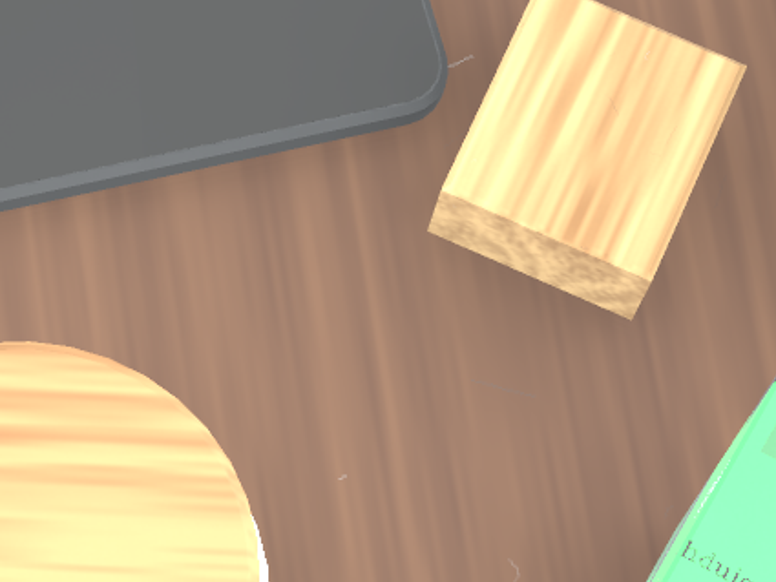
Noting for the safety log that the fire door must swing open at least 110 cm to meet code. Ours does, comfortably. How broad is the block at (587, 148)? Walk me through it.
Depth ≈ 65.0 cm
Edge pixels: (482, 102), (689, 193)
Apparent span = sqrt((689 - 482)^2 + (193 - 102)^2) = 226 px
Focal length ≈ 3490 px
True span = depth * apparent span / focal length = 65.0 * 226 / 3490 = 4.2 cm
